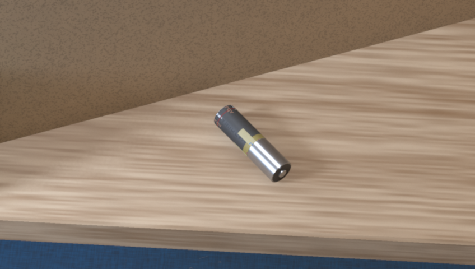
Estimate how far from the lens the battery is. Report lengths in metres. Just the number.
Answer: 0.857
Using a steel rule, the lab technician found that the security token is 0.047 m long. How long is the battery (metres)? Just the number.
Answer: 0.068
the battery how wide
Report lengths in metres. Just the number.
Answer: 0.017
